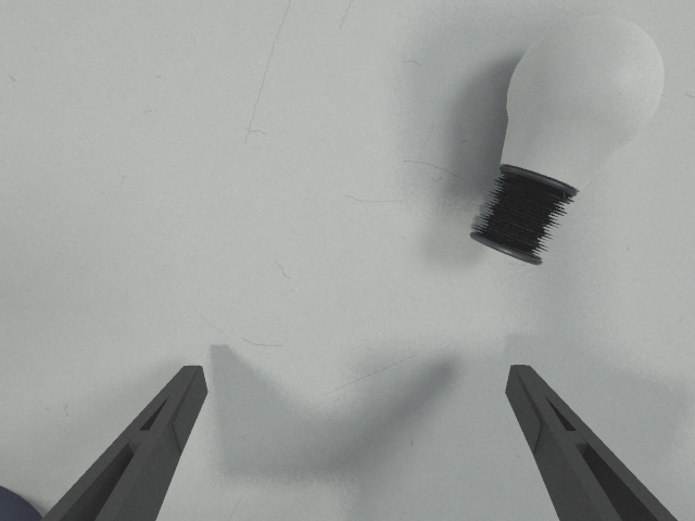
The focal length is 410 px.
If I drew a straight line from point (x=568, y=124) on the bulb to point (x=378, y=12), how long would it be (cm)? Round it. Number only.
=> 5
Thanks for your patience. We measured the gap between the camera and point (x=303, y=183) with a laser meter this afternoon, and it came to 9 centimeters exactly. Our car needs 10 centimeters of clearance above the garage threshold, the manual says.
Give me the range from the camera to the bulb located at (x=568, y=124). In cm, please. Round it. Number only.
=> 7
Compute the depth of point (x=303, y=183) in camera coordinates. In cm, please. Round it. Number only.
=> 9
